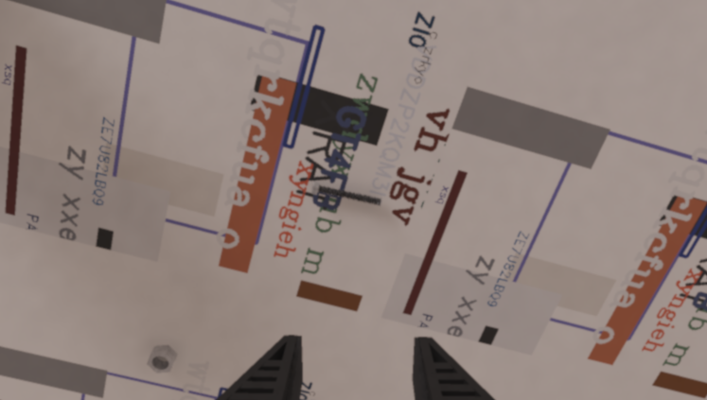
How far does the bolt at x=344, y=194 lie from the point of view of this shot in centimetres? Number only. 19.8
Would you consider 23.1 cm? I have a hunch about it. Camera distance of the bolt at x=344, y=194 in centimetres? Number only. 19.8
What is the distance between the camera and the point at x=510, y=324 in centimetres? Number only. 22.3
